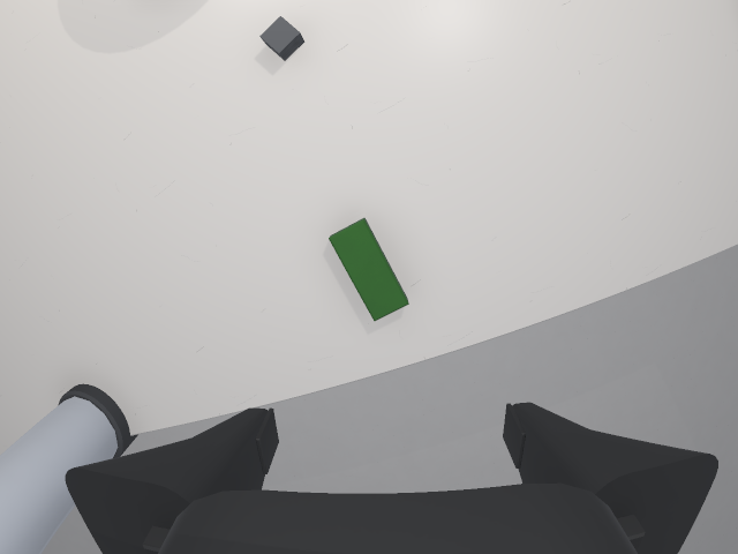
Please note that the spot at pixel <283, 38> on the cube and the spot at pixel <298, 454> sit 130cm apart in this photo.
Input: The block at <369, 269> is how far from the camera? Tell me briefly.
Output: Depth: 33.1cm.
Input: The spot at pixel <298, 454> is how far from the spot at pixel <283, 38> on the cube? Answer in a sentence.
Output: The answer is 130cm.
